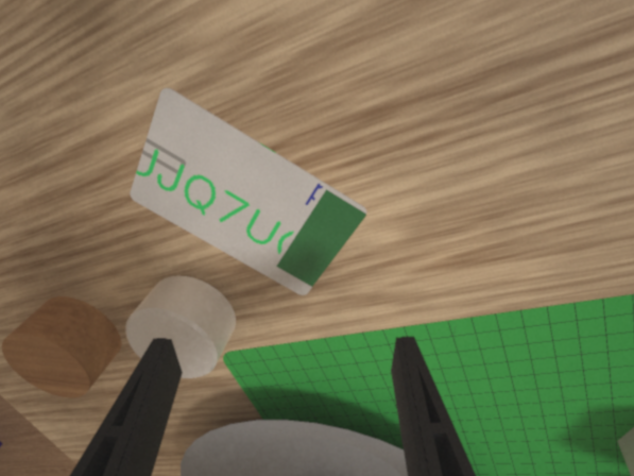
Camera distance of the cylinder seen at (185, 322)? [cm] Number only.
17.9
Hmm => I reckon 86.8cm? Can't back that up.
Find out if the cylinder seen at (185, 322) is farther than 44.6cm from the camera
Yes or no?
no
